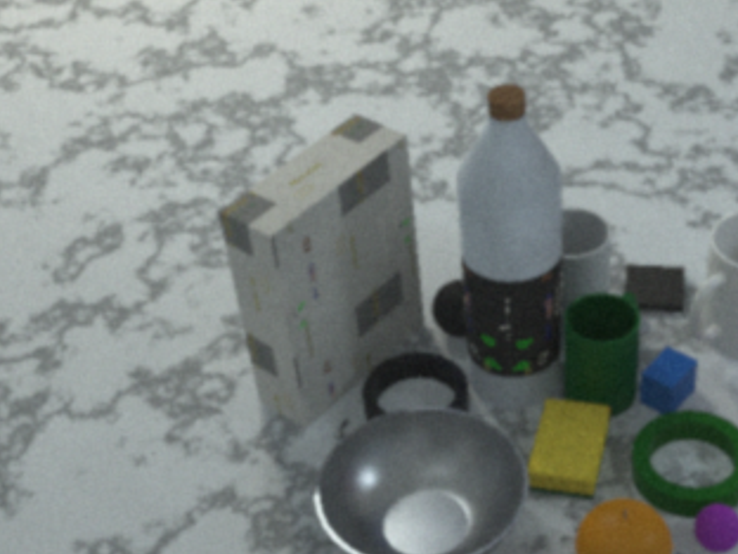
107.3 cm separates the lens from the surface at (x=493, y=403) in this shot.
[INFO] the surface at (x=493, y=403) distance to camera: 107.3 cm
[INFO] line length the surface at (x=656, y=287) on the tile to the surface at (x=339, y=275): 29.1 cm
